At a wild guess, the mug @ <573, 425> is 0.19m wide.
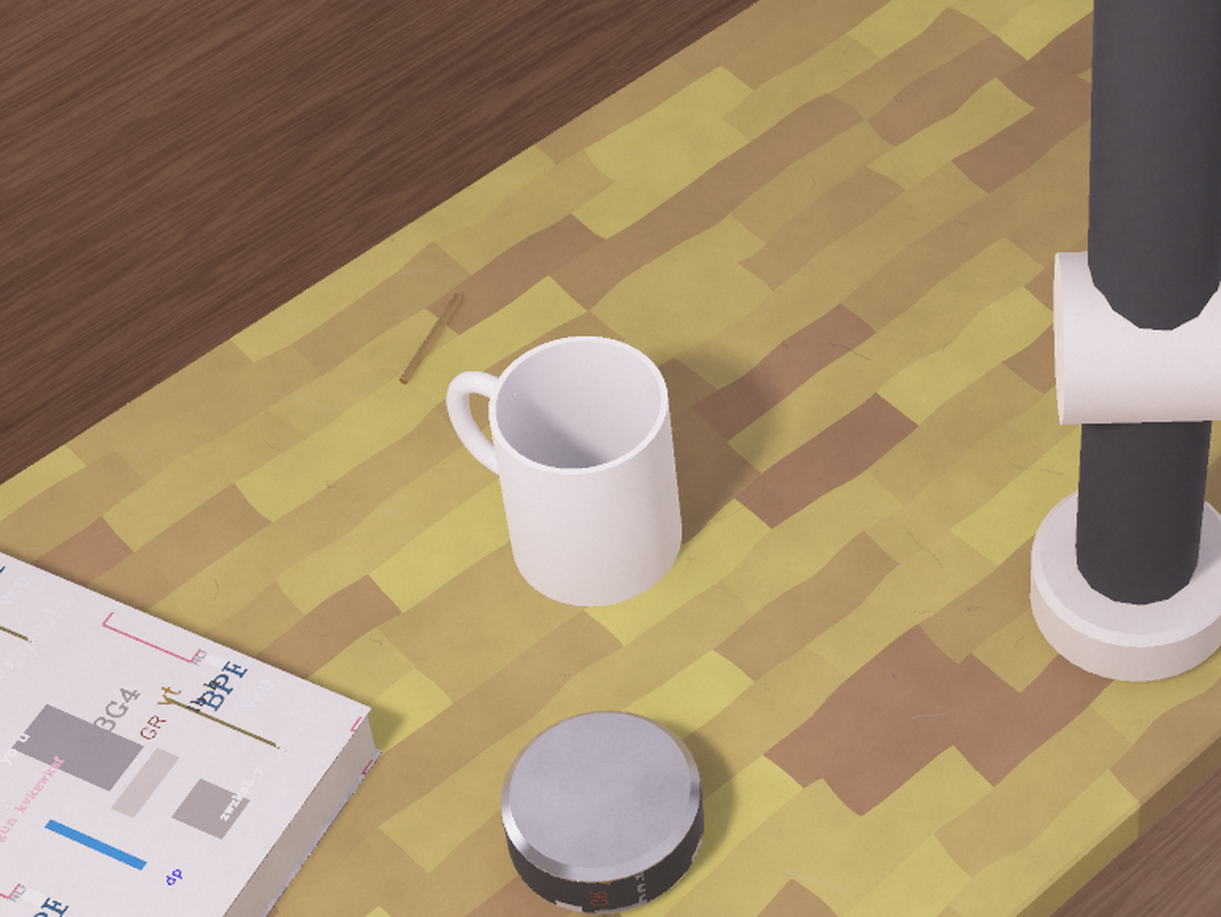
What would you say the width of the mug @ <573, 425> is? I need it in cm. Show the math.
Distance from the camera ≈ 136.5 cm
Endpoints: (504, 500), (672, 441)
Apparent size = √((672 - 504)² + (500 - 441)²) = 178 px
Focal length ≈ 3060 px
Actual size = distance from the camera × apparent size / focal length = 136.5 × 178 / 3060 = 7.9 cm
